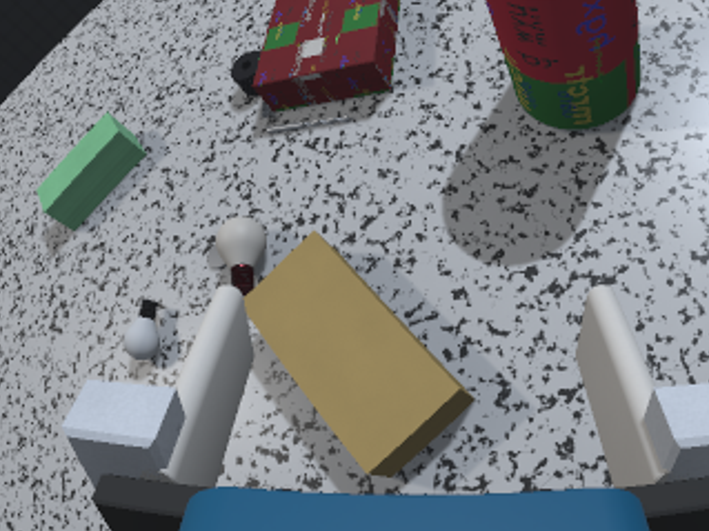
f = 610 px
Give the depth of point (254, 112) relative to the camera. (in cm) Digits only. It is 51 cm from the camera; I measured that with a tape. 51
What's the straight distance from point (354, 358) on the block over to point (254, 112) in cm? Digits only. 26
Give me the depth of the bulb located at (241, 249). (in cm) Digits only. 42
